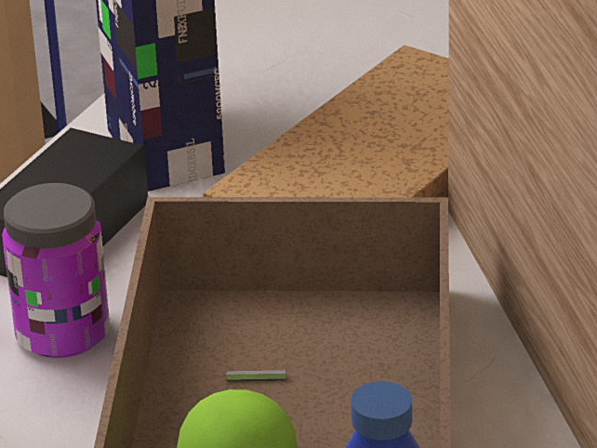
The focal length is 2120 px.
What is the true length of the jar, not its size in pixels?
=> Around 11 cm long.
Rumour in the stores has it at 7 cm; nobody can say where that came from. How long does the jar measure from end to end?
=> About 11 cm, I think.
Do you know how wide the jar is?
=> I'd say 6 cm.
